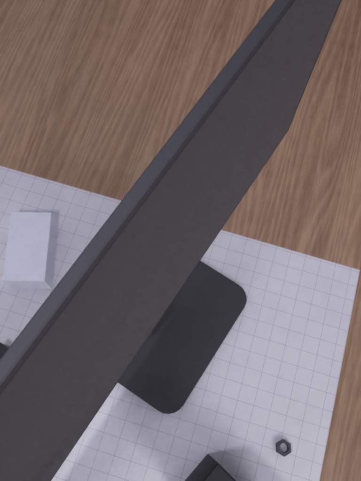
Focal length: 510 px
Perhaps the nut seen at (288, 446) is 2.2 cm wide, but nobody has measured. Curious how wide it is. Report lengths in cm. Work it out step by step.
Distance from the camera ~ 70.3 cm
Edges: (276, 448), (290, 447)
Size in pixels = sqrt((290 - 276)**2 + (448 - 447)**2) = 14 px
Actual size = distance from the camera * size in pixels / focal length = 70.3 * 14 / 510 = 1.9 cm
